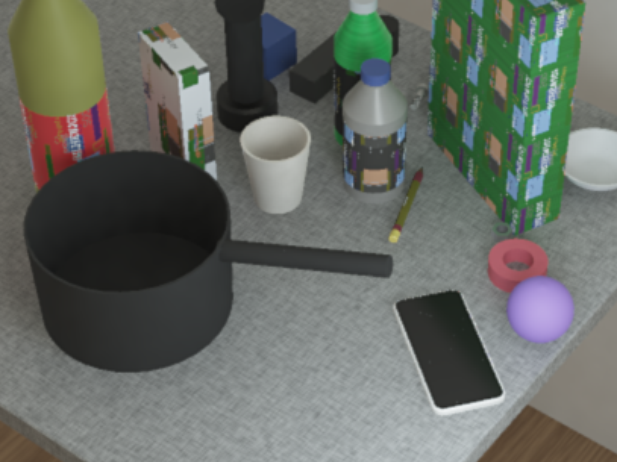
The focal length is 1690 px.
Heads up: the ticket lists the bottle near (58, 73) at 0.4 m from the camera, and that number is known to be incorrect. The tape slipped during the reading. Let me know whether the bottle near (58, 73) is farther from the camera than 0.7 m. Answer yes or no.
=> yes
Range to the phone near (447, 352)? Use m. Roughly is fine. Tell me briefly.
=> It's about 1.7 m away.
